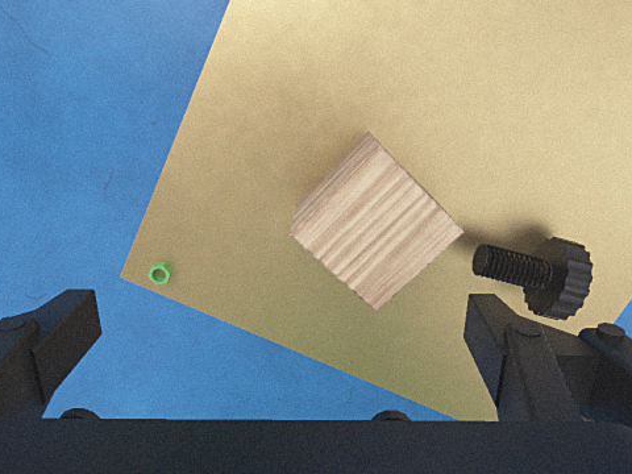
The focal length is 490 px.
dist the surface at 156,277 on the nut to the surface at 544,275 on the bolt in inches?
I'd say 7.4 inches.
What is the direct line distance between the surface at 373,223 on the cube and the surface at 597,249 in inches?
About 5.2 inches apart.
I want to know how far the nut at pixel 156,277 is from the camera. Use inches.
It's 9.9 inches away.
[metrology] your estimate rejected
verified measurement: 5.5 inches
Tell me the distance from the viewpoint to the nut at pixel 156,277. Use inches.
It's 5.5 inches away.
